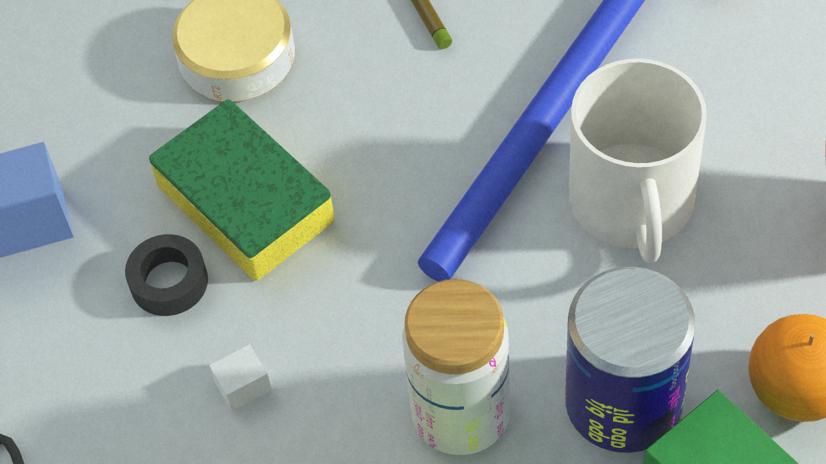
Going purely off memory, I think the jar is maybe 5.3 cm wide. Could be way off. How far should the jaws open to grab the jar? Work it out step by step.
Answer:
Distance ≈ 104.1 cm
Opposite edges: (406, 369), (508, 364)
Apparent size = √((508 - 406)² + (369 - 364)²) = 102 px
Focal length ≈ 1770 px
Physical size = distance · apparent size / focal length = 104.1 · 102 / 1770 = 6.0 cm
